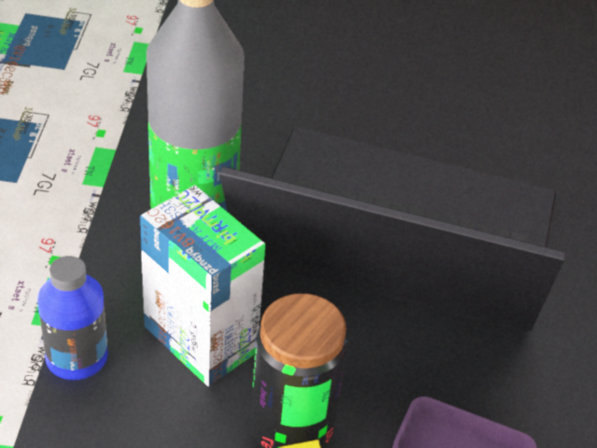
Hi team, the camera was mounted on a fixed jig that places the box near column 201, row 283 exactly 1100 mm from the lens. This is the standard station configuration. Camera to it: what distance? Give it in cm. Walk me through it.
Depth = 110.0 cm (your figure)
So the depth is 110.0 cm.
